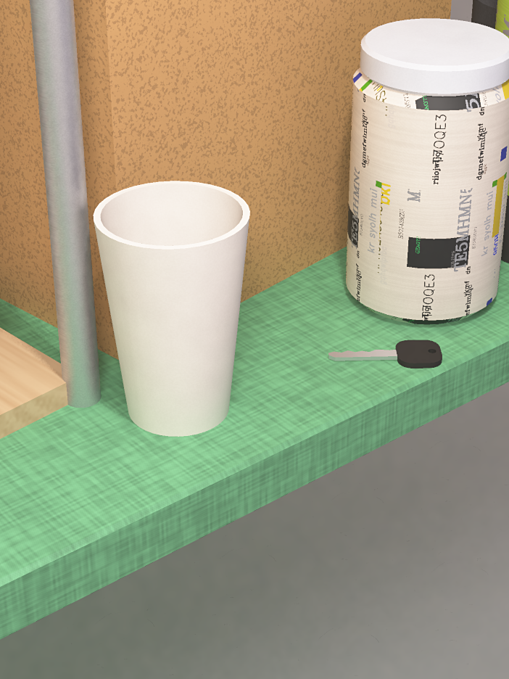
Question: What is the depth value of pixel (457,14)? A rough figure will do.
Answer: That's 78in.

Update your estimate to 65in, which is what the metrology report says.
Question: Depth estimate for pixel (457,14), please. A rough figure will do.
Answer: That's 65in.

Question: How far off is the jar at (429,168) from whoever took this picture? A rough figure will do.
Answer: That's 22in.

